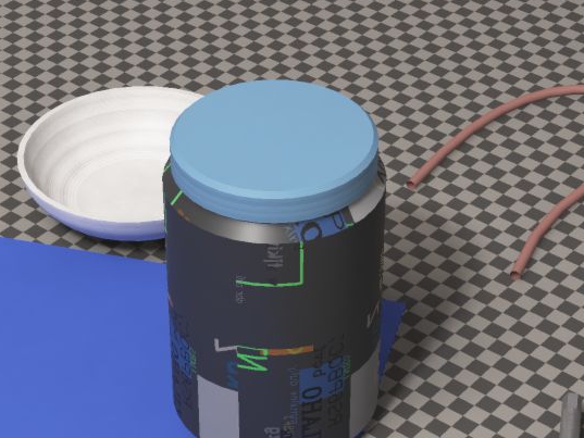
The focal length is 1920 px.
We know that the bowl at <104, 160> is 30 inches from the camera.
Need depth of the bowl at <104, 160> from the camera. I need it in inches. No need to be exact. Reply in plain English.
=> In camera coordinates, the bowl at <104, 160> has a depth of 30 inches.
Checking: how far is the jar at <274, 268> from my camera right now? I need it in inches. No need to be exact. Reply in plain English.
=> The jar at <274, 268> sits 23 inches from the camera.
